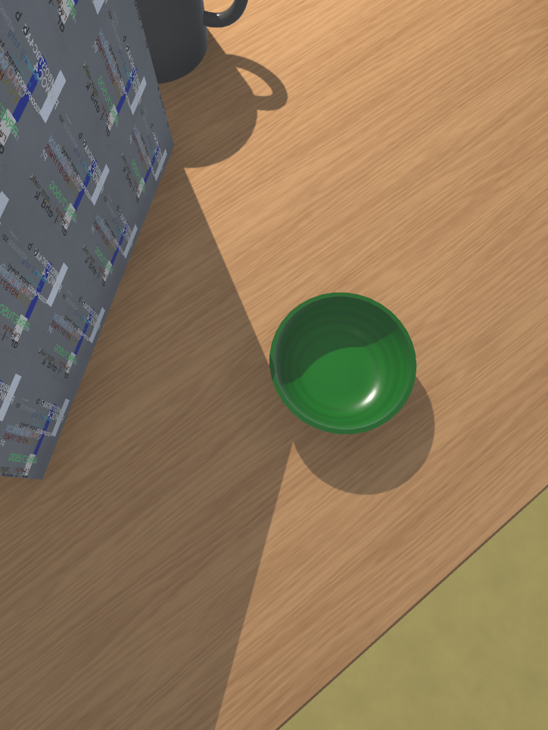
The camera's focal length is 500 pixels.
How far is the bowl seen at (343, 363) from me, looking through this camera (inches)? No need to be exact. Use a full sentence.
Seen from the camera, the bowl seen at (343, 363) lies at a depth of 13 inches.
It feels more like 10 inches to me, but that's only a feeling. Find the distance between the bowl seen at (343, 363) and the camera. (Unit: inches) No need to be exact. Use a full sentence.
The bowl seen at (343, 363) is at a depth of 13 inches.
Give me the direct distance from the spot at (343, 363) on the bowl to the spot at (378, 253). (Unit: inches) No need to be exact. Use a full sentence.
The spot at (343, 363) on the bowl and the spot at (378, 253) are 4 inches apart.
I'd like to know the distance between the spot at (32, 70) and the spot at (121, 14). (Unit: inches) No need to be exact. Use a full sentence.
The vector from the spot at (32, 70) to the spot at (121, 14) has a length of 3 inches.
